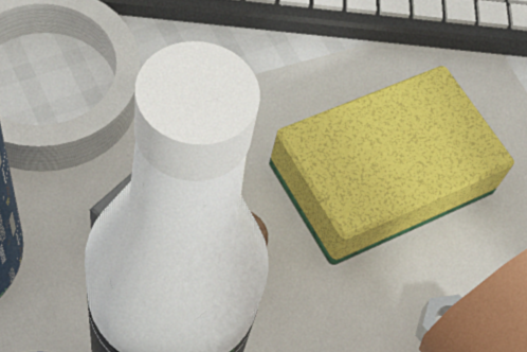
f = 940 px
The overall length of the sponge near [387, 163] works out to 4.2 inches.
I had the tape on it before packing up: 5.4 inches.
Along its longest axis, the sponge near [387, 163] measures 5.4 inches.
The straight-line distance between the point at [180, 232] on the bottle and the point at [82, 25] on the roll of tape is 14.1 inches.
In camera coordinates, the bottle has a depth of 13.1 inches.
